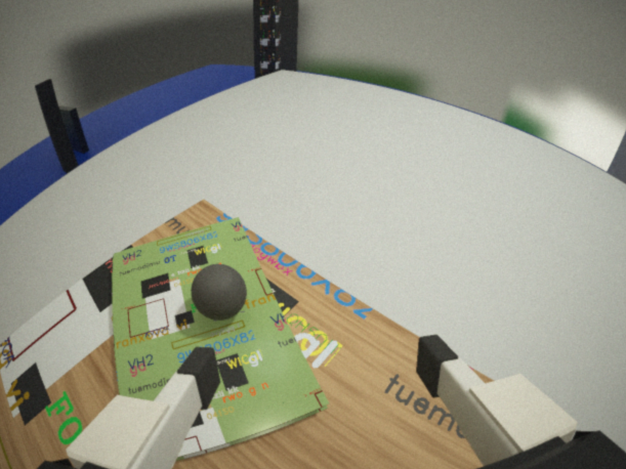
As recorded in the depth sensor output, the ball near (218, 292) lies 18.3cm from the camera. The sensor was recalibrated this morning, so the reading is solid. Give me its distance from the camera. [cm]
18.3cm
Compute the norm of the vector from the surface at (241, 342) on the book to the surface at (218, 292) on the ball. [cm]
4.1cm
